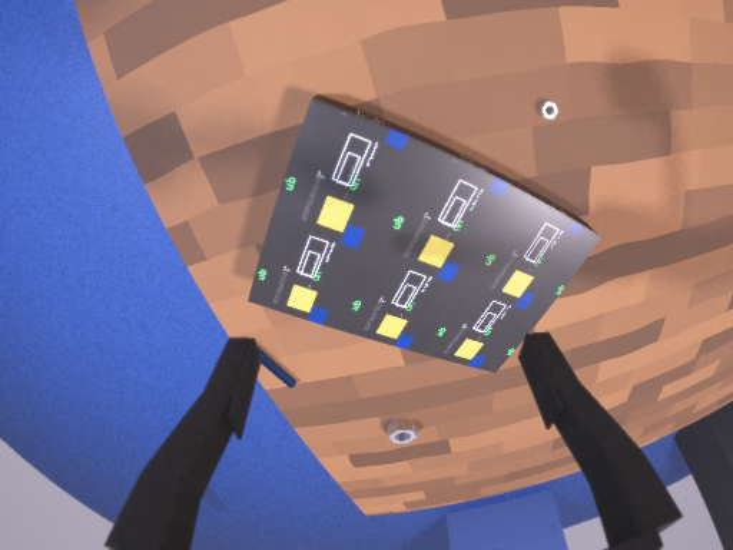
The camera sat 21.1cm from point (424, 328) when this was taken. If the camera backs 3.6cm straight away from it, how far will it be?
Going by the figure you gave, it's 24.7cm.
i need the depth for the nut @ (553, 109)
It's 15.8cm away.
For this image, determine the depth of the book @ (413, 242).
Depth: 18cm.
